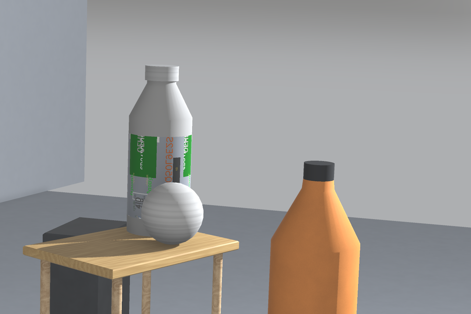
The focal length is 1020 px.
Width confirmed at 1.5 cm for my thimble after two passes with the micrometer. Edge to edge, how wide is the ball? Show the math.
Depth ≈ 85.6 cm
Edges: (141, 213), (203, 213)
Size in the image = 203 - 141 = 62 px
True size = depth * size in the image / focal length = 85.6 * 62 / 1020 = 5.2 cm
